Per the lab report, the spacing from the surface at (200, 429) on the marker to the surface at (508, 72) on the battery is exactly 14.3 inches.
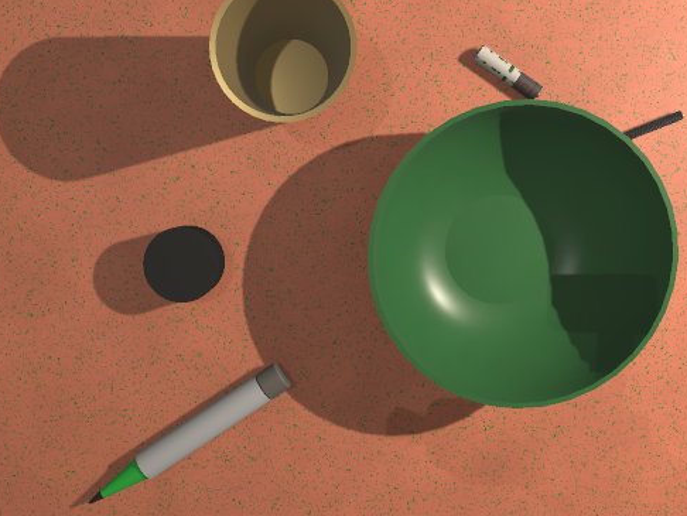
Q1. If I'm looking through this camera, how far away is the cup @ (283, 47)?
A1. 22.6 inches

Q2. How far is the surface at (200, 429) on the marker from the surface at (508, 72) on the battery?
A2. 14.3 inches

